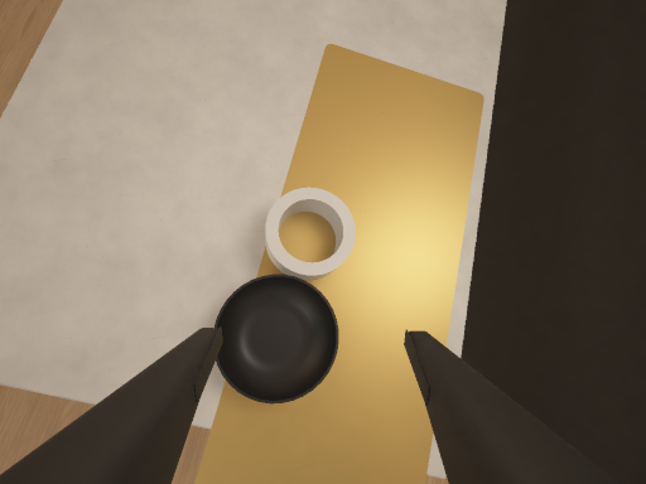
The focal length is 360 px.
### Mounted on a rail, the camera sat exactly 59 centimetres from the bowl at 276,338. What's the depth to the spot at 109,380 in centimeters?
54.6 centimetres

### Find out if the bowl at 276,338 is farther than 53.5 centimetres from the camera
yep

